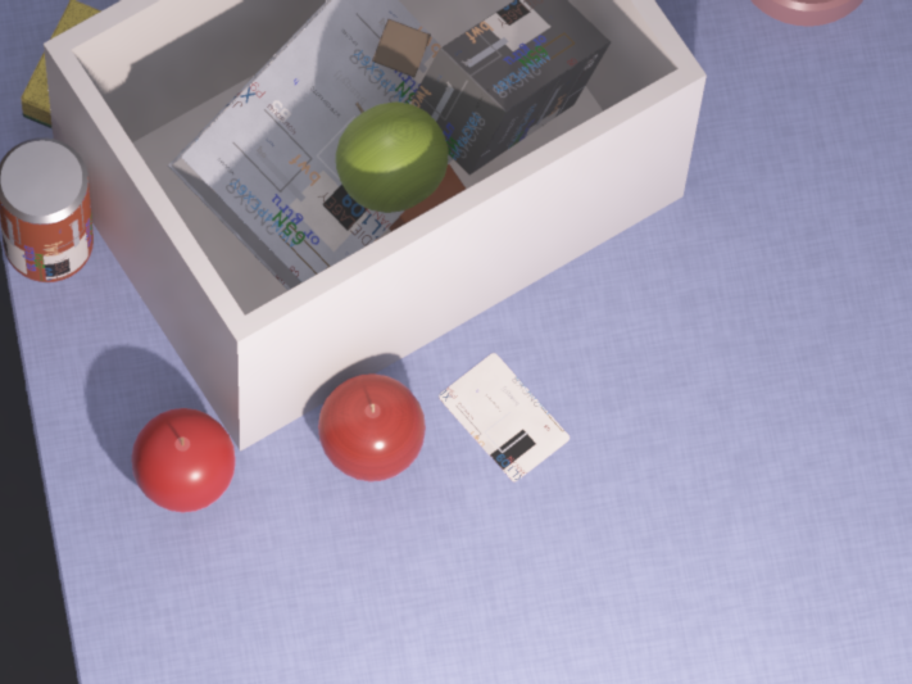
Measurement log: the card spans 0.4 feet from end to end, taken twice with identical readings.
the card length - 0.4 feet.
